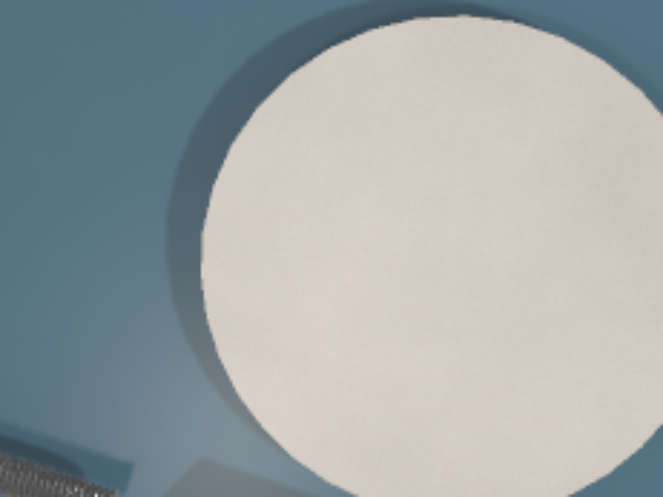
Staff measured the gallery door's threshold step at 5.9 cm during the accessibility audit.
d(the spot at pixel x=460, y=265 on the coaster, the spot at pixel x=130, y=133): 6.5 cm
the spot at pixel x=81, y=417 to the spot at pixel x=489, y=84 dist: 10.4 cm
